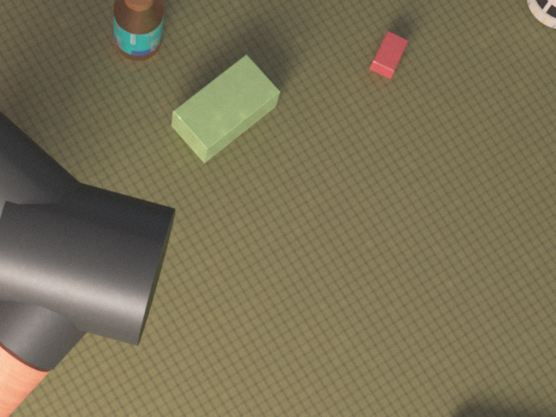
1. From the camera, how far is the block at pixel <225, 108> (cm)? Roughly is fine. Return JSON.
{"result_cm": 139}
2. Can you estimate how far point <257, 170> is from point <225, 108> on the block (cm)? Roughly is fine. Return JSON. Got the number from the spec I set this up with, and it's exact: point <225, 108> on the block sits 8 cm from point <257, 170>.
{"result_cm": 8}
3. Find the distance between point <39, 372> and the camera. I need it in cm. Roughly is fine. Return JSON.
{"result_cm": 95}
